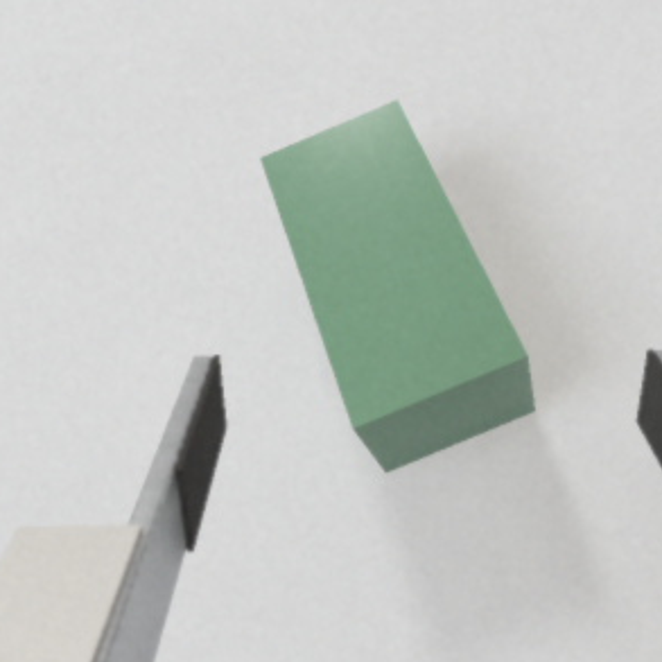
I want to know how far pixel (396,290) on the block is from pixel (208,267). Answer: 83 millimeters
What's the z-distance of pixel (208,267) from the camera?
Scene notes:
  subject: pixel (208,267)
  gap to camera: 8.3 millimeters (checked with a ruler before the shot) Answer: That 8.3 millimeters doesn't fit this picture. I'd estimate 245 millimeters.
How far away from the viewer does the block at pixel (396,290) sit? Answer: 182 millimeters
